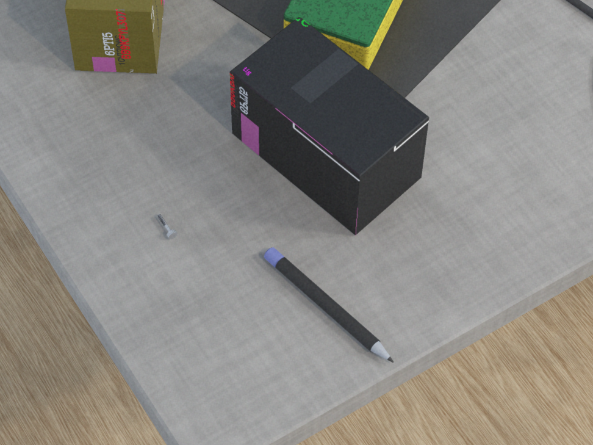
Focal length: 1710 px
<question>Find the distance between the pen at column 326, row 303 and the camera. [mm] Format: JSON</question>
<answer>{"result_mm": 1153}</answer>
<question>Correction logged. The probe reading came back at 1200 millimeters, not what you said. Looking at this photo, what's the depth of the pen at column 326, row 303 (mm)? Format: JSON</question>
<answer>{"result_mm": 1200}</answer>
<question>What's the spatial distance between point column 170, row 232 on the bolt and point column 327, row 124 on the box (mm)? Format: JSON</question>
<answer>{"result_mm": 140}</answer>
